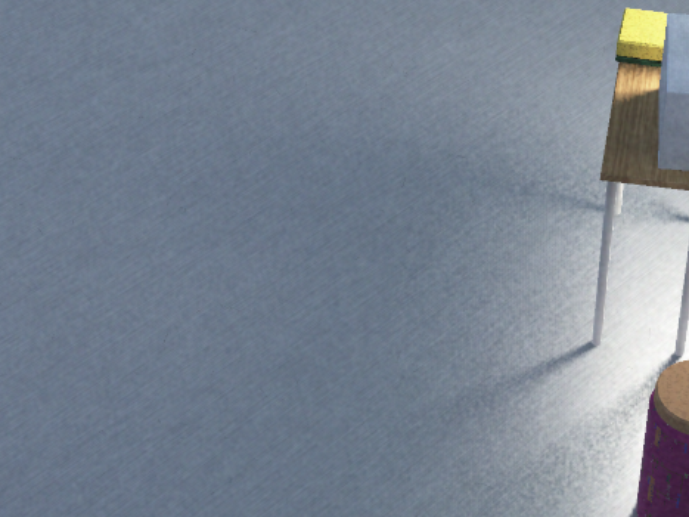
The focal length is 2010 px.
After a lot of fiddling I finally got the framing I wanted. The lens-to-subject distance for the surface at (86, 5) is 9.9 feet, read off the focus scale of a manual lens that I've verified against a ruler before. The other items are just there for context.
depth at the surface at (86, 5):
9.9 feet
